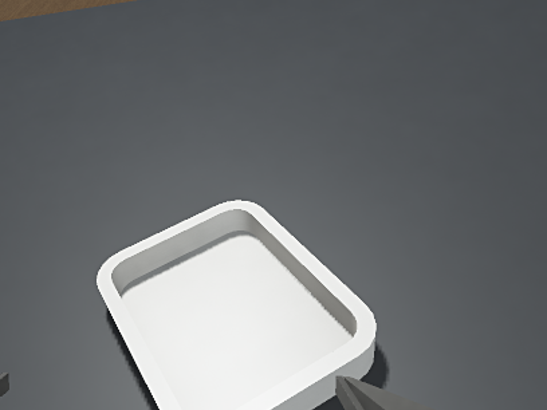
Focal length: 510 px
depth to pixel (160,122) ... 43.4 centimeters
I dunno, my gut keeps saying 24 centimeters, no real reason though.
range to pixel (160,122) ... 43.4 centimeters
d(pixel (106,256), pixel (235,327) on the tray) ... 10.6 centimeters
